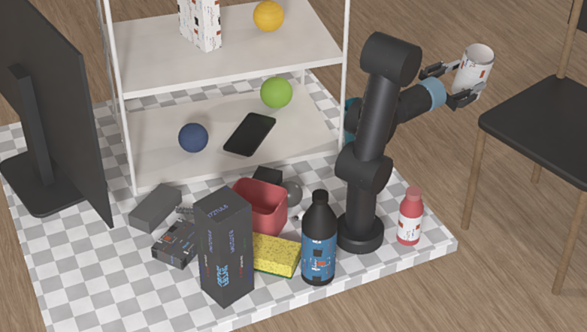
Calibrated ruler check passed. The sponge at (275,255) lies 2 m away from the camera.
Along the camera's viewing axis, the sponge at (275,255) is 2 m out.
